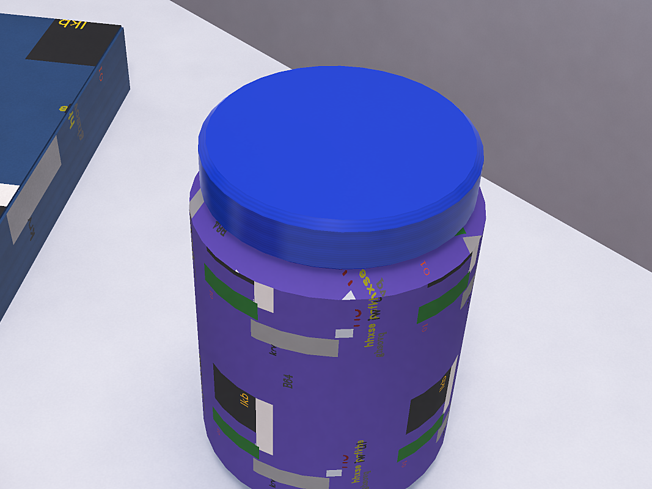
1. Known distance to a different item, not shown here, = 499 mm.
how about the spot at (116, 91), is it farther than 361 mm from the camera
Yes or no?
Yes
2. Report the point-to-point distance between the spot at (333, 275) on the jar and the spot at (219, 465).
101 mm
